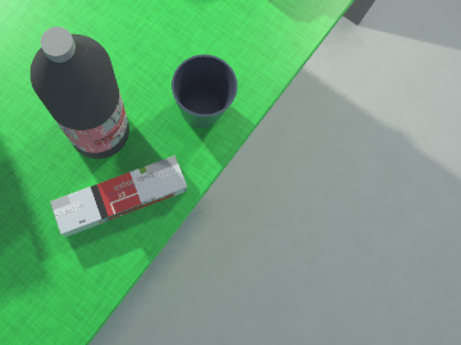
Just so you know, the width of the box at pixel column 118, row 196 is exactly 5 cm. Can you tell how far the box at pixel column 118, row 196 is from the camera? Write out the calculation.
Actual size = 5.0 cm (as stated)
Edge pixels: (112, 179), (125, 214)
Size in the image = √((125 − 112)² + (214 − 179)²) = 37 px
Focal length ≈ 580 px
Depth = focal length × actual size / size in the image = 580 × 5.0 / 37 = 78.4 cm
